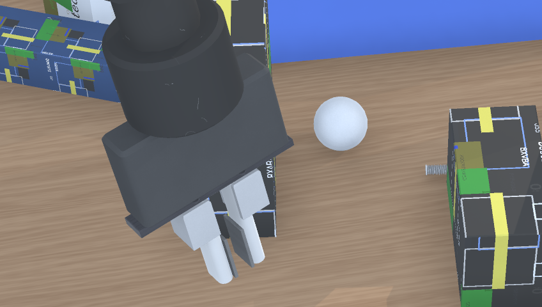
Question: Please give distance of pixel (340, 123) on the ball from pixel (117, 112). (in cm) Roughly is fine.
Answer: ~18 cm

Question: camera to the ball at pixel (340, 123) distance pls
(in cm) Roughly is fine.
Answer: ~129 cm

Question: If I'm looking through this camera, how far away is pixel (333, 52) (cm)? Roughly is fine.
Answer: ~138 cm

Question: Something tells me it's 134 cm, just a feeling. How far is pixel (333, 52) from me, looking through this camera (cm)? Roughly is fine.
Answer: ~138 cm

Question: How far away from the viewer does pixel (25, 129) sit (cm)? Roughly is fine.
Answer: ~135 cm

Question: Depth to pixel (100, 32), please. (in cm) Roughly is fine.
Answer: ~136 cm

